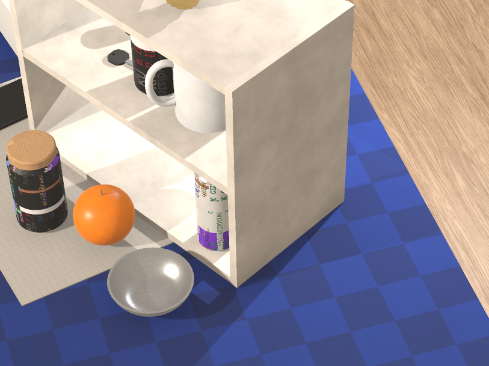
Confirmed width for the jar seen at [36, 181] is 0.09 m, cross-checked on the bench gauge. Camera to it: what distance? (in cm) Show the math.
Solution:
Real size = 9.0 cm (your figure)
Opposite edges: (10, 185), (62, 176)
Size in the image = sqrt((62 - 10)^2 + (185 - 176)^2) = 53 px
Focal length: about 1450 px
Depth = focal length * real size / size in the image = 1450 * 9.0 / 53 = 246.2 cm
